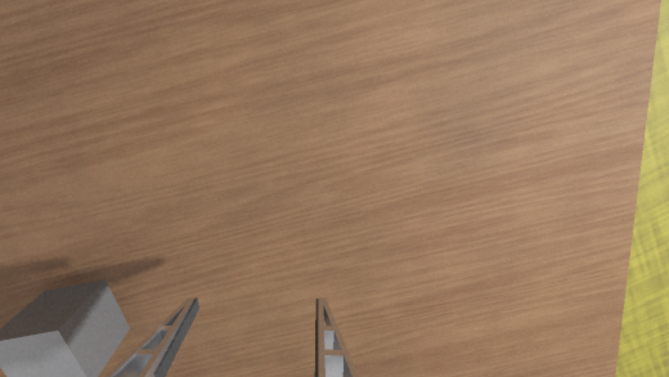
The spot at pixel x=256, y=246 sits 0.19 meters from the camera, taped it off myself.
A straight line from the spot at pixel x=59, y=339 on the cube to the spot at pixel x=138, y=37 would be 0.16 meters long.
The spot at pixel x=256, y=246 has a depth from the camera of 0.19 meters.
